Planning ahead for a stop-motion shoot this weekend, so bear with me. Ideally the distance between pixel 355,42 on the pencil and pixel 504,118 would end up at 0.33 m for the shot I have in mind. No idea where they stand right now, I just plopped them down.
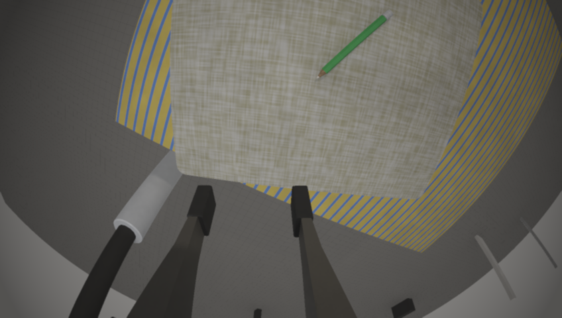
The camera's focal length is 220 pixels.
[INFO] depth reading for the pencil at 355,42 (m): 0.25
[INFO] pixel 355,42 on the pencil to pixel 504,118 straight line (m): 0.38
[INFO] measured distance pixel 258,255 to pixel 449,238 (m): 1.88
